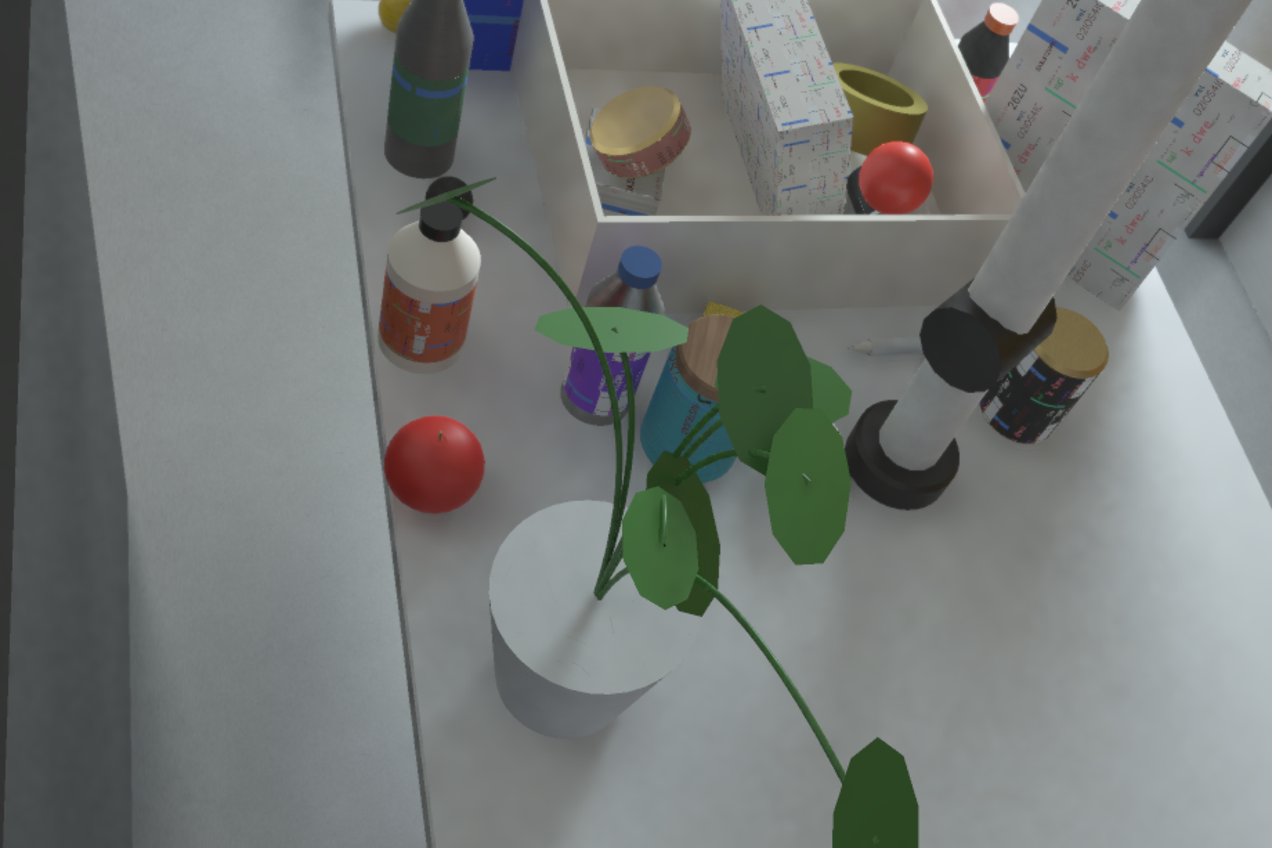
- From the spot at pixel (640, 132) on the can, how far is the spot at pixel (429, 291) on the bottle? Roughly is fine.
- Somewhere around 27cm.
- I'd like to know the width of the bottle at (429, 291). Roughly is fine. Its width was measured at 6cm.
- Based on your figure, 6cm.
